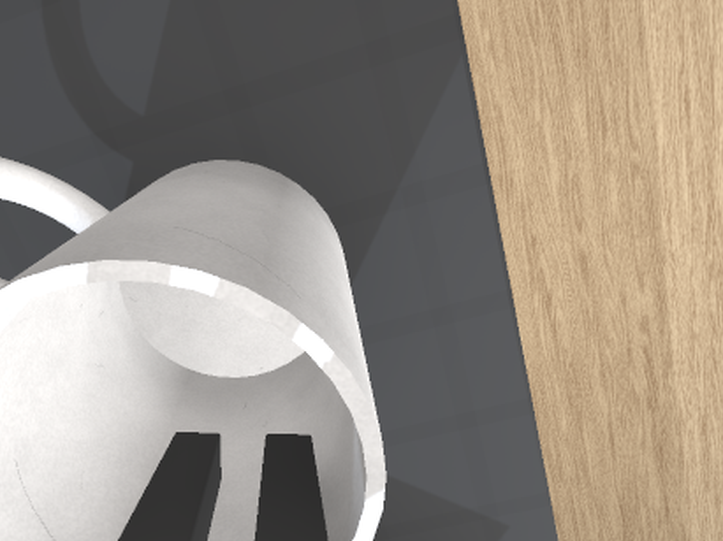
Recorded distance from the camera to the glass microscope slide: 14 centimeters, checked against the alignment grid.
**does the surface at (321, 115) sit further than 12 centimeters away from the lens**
Yes

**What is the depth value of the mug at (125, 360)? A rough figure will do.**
15 centimeters

